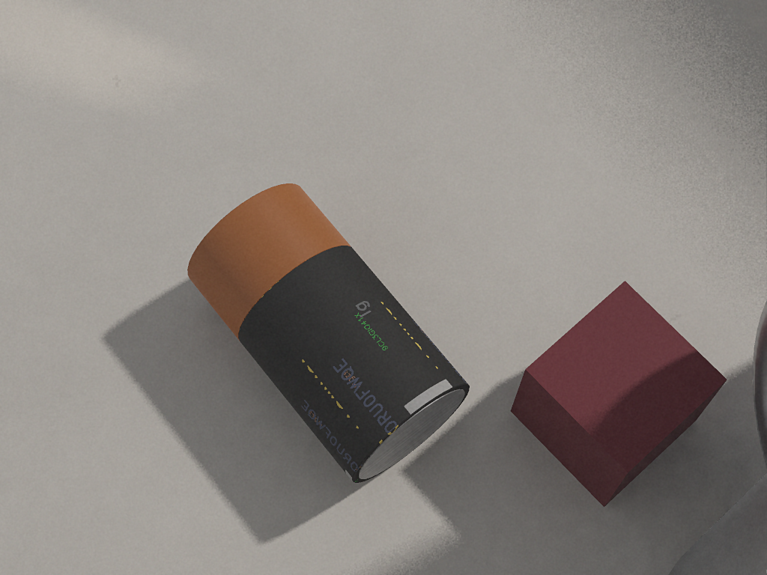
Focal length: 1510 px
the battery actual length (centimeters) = 7
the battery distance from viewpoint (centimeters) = 32
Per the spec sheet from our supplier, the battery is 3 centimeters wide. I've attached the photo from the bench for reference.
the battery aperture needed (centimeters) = 3
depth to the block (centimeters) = 30
